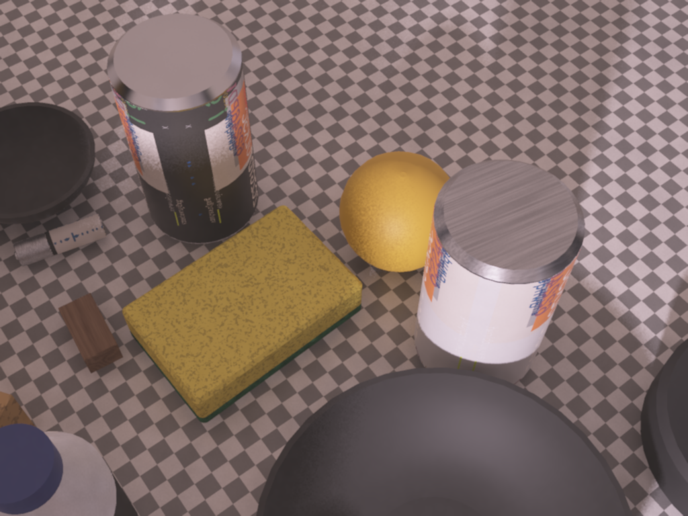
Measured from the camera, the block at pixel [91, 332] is 472 mm away.
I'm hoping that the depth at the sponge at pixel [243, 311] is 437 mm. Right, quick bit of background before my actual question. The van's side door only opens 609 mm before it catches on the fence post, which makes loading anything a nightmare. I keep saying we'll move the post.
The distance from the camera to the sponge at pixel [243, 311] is 467 mm.
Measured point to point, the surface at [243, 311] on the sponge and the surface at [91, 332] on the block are 82 mm apart.
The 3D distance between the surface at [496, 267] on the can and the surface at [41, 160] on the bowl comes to 313 mm.
